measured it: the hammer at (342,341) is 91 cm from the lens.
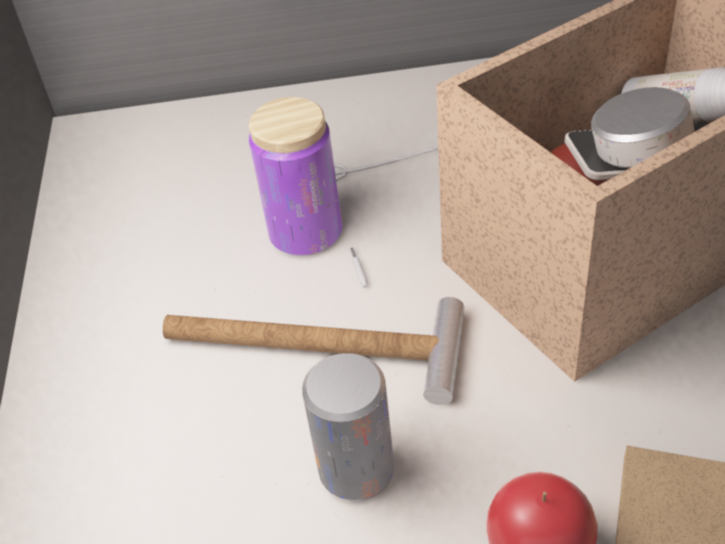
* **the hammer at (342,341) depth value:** 91 cm
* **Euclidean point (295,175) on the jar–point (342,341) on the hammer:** 16.9 cm
